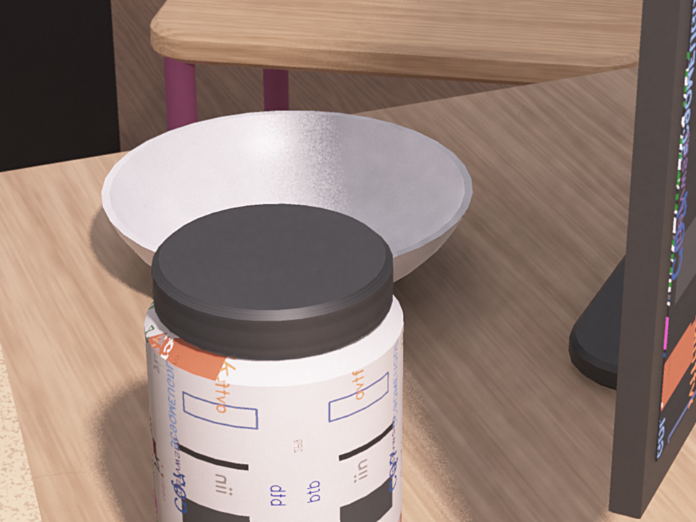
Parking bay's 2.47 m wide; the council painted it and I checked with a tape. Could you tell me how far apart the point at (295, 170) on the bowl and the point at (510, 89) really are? ~0.154 m
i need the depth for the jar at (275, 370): ~0.521 m
